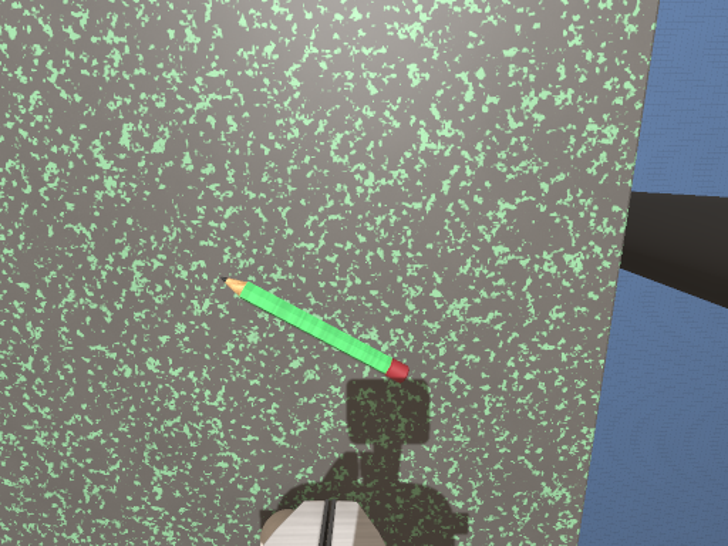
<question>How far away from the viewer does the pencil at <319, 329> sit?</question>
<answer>20.9 cm.</answer>
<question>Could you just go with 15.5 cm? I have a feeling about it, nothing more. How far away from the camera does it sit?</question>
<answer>20.9 cm.</answer>
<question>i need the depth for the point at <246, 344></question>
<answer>22.2 cm.</answer>
